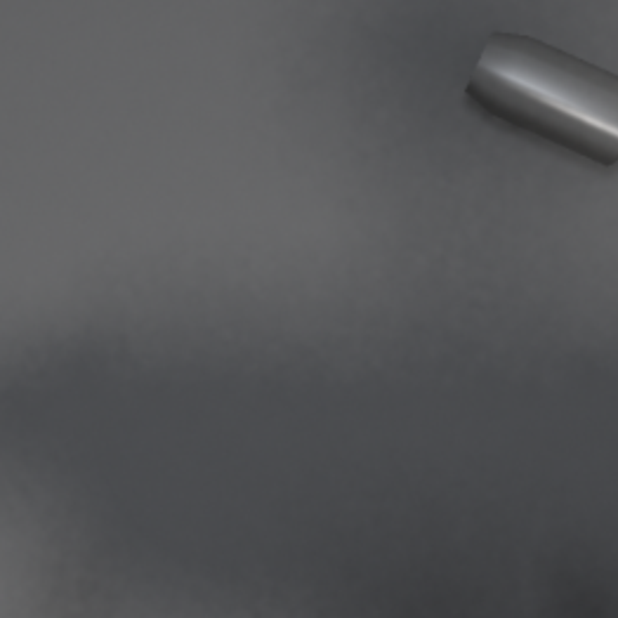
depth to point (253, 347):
20.5cm.
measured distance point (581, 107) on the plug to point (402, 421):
6.1cm.
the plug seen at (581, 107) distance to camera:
19.6cm.
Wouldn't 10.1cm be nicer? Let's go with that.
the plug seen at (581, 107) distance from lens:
19.6cm.
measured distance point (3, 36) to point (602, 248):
11.5cm.
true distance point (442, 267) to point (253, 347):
3.7cm.
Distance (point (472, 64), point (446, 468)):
7.2cm.
